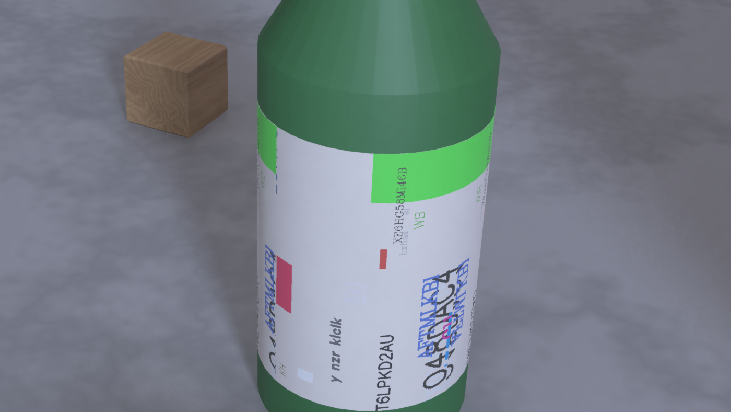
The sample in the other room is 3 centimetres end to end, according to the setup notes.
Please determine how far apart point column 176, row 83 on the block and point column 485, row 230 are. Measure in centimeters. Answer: 15 centimetres
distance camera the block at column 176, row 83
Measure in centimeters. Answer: 52 centimetres
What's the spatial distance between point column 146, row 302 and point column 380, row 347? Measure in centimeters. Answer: 11 centimetres
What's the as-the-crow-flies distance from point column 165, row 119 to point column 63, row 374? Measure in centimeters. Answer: 17 centimetres
